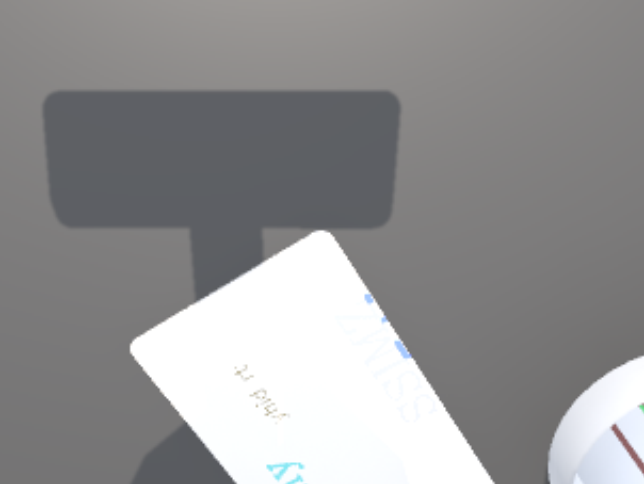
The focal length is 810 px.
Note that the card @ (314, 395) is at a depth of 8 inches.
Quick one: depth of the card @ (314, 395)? 8 inches
